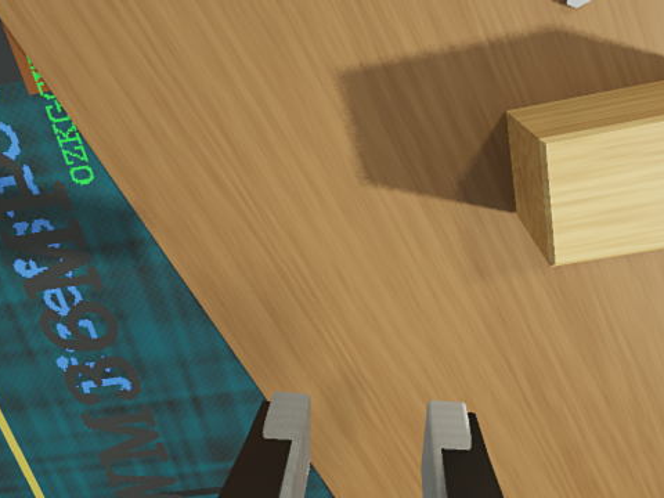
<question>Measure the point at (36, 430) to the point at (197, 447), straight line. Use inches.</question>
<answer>Around 2 inches</answer>
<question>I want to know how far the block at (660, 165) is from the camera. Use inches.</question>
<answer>Around 4 inches</answer>
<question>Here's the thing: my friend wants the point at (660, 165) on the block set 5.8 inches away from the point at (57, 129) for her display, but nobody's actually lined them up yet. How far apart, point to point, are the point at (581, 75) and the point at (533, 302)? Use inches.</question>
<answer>Around 2.3 inches</answer>
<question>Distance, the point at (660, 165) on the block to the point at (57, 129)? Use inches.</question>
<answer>Around 5.3 inches</answer>
